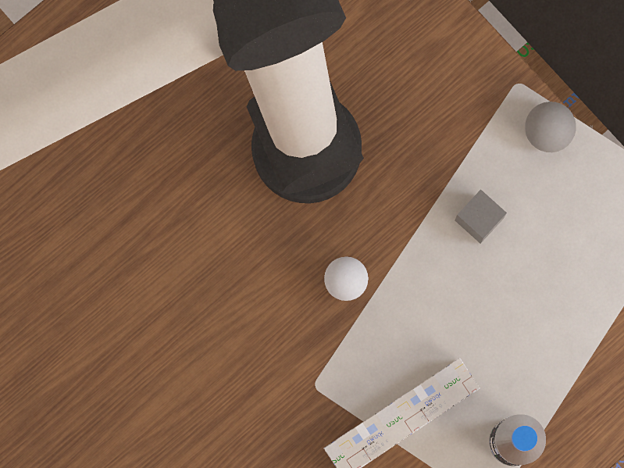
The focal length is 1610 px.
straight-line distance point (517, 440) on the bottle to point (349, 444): 0.8 feet
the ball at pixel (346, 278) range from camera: 6.7 feet
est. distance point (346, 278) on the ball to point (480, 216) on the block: 0.6 feet
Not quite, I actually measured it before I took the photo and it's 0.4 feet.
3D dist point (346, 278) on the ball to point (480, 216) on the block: 0.4 feet
